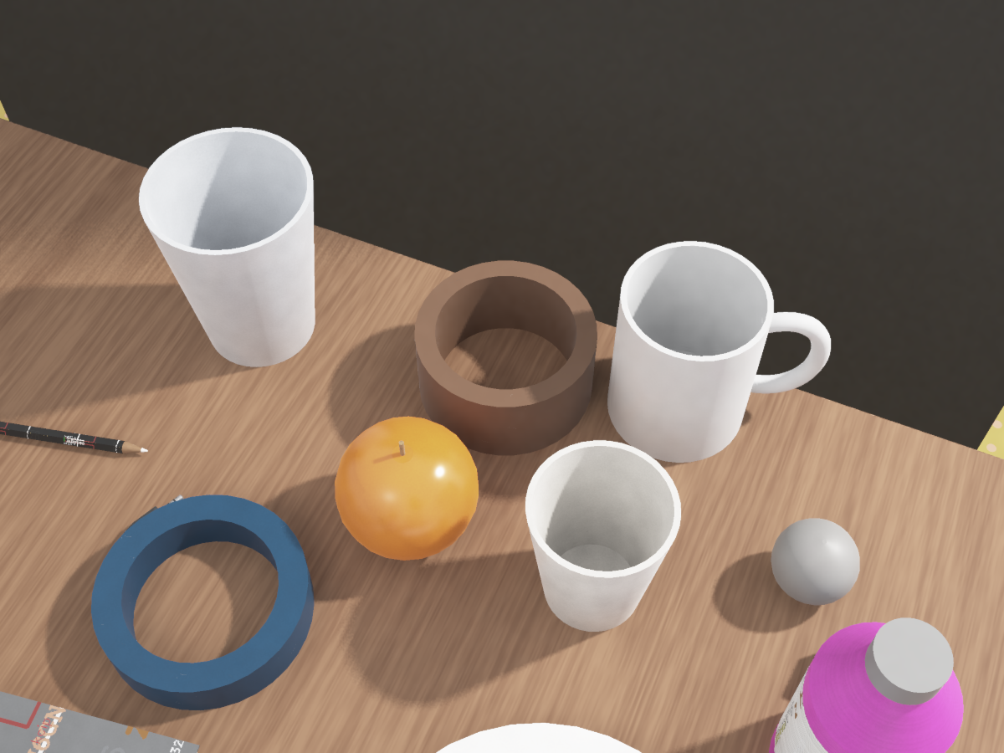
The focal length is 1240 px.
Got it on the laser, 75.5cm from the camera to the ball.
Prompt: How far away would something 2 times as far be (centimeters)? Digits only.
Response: 151

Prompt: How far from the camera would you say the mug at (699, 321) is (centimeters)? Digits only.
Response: 87

